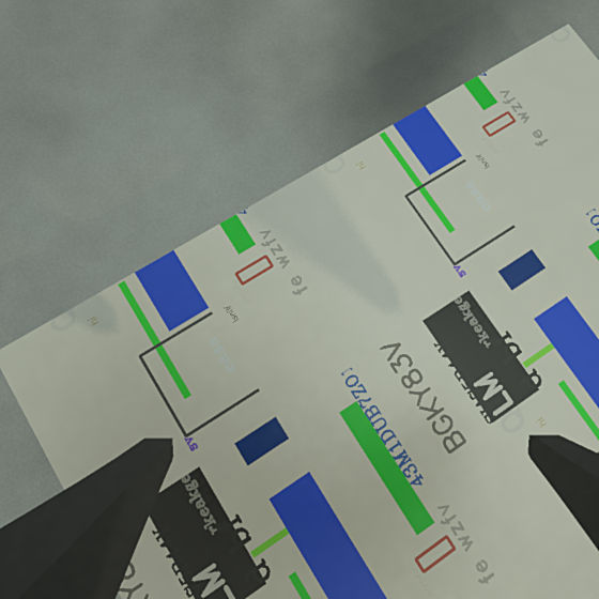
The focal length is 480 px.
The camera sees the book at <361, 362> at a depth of 146 mm.
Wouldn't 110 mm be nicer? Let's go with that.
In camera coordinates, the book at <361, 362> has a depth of 146 mm.
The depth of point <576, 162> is 163 mm.
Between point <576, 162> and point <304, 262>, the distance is 100 mm.
